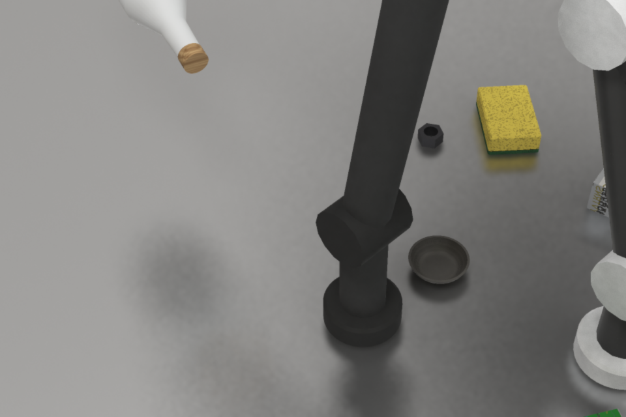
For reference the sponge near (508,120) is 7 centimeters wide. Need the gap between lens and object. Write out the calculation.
Actual span ~ 7.0 cm (your figure)
Edges: (480, 121), (536, 118)
Span in the image = sqrt((536 - 480)**2 + (121 - 118)**2) = 56 px
Focal length ~ 1040 px
Depth = focal length * actual span / span in the image = 1040 * 7.0 / 56 = 130.0 cm
